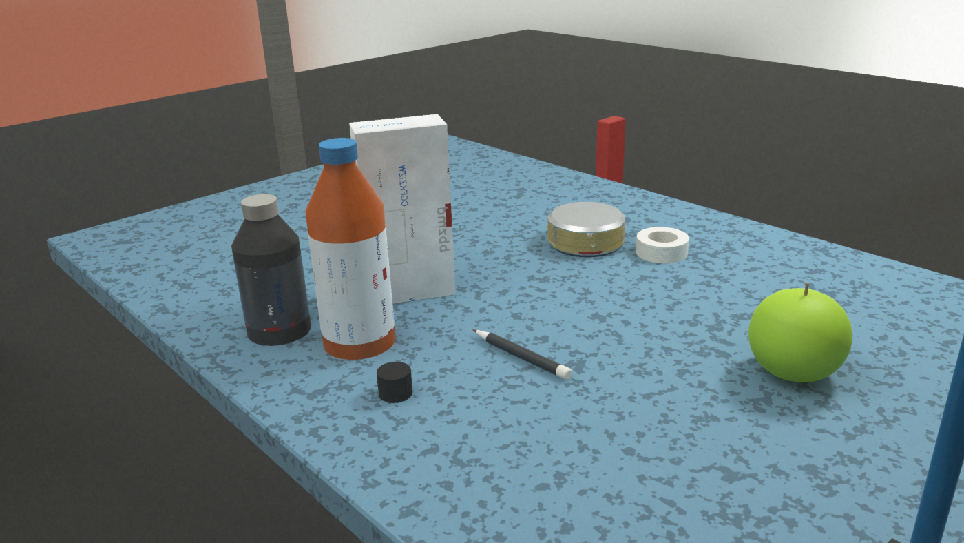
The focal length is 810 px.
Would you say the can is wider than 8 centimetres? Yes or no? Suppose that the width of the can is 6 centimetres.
No
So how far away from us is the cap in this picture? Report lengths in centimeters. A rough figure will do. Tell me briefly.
The camera is separated from the cap by 46 centimetres.
